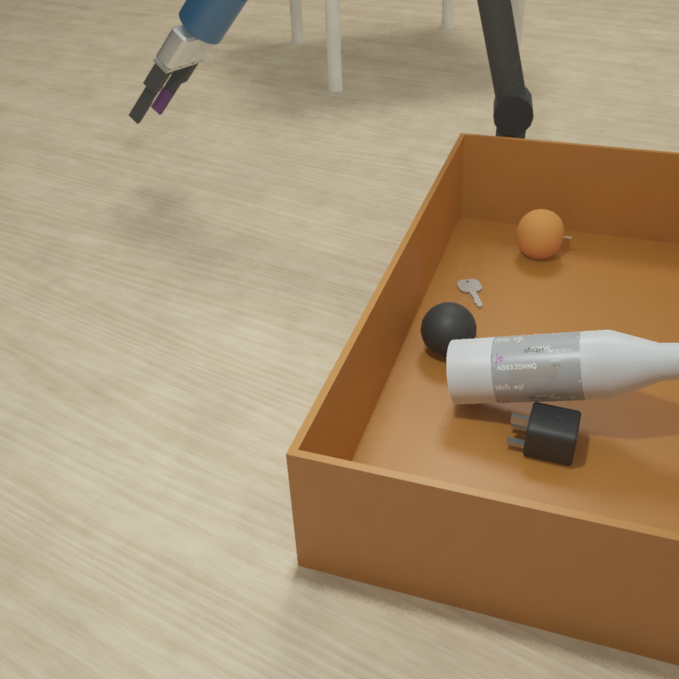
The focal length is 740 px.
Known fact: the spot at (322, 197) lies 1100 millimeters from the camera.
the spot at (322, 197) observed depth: 1100 millimeters.
